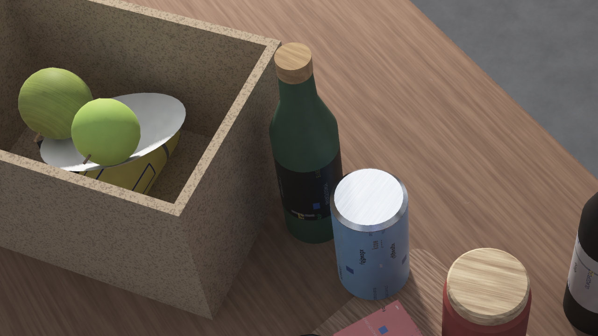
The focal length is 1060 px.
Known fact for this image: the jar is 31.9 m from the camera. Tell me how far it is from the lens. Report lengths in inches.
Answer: Roughly 31.9 in. The 31.9 m figure must have the wrong number or unit.
